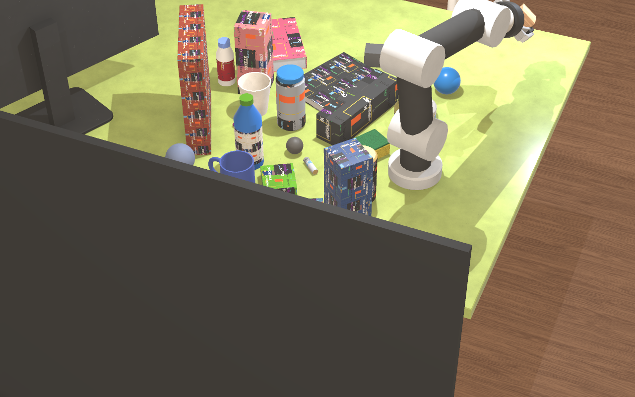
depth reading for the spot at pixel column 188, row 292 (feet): 7.6
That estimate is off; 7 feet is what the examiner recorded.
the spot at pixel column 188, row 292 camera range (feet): 7
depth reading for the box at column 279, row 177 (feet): 7.4
